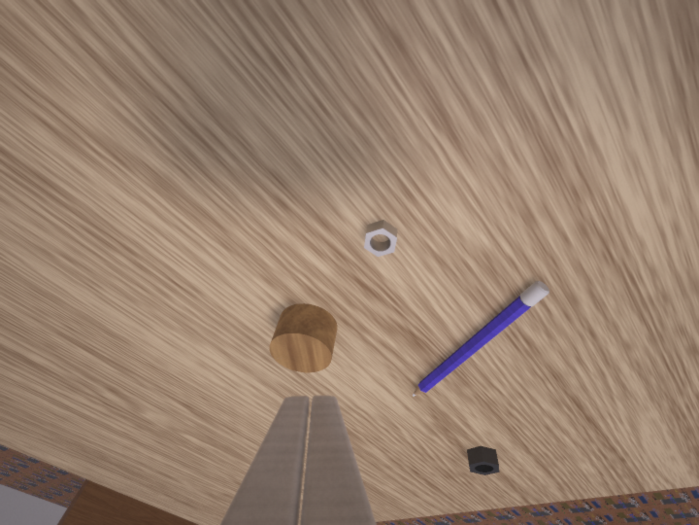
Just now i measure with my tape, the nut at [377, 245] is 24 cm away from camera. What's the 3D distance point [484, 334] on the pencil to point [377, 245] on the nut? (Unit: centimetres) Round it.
12 cm
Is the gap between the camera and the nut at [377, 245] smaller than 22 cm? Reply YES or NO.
NO
